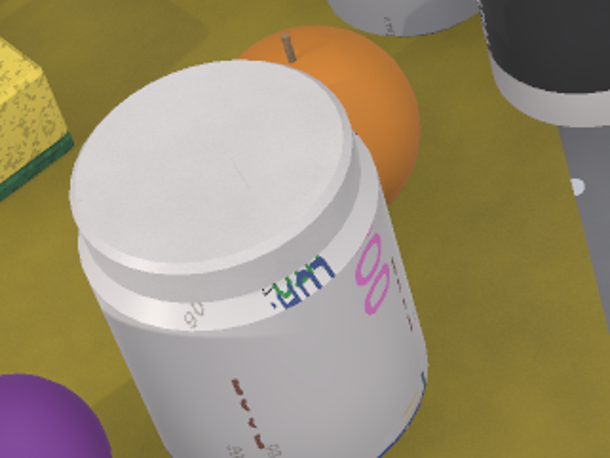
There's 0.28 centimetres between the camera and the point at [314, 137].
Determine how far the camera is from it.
That 0.28 centimetres doesn't fit this picture. I'd estimate 50.1 centimetres.

